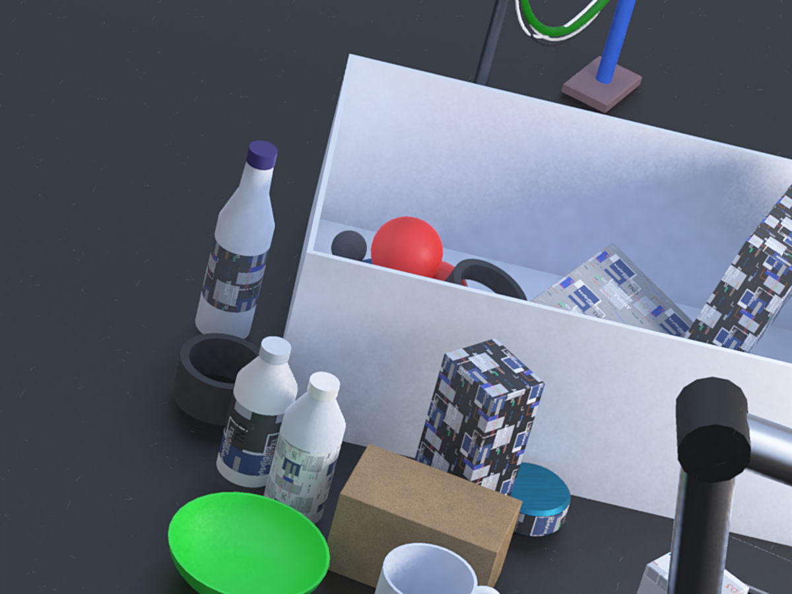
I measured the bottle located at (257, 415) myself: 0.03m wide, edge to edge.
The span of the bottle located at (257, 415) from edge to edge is 0.03m.
